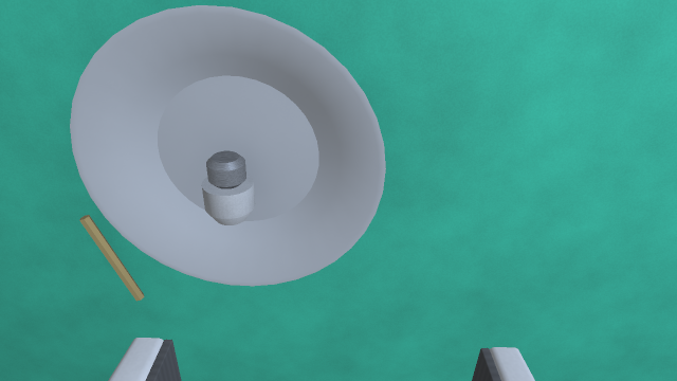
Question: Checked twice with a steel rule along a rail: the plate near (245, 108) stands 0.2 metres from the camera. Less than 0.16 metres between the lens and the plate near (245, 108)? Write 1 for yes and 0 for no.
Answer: 0

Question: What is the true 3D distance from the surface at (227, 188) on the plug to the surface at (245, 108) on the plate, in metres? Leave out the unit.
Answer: 0.04

